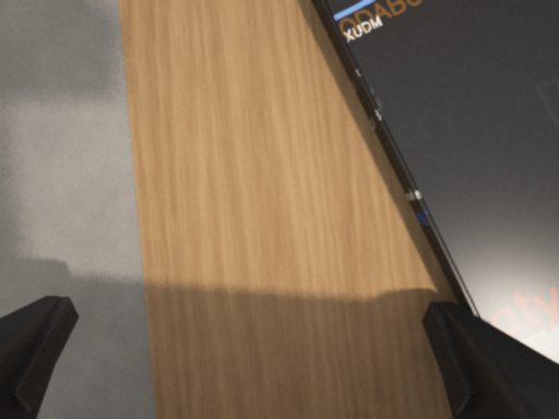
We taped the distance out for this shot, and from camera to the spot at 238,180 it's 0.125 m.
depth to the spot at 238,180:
0.125 m.
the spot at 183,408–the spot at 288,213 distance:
0.075 m.
